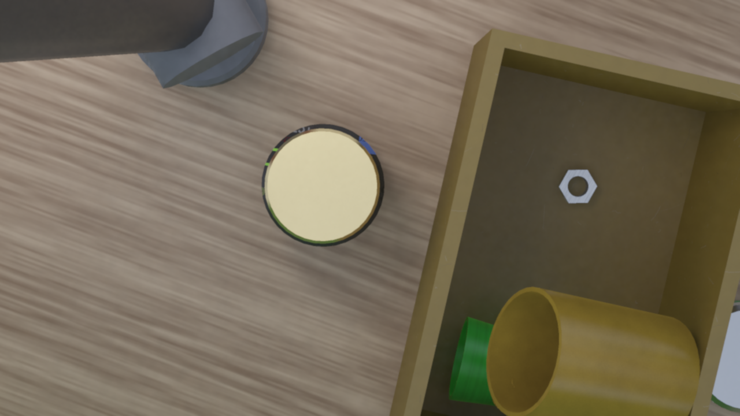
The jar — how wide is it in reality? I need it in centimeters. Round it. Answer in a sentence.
Width-wise, the jar comes in at 9 cm.
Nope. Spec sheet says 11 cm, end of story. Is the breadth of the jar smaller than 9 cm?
No.
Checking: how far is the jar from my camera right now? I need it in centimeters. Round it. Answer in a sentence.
Along the camera's viewing axis, the jar is 127 cm out.
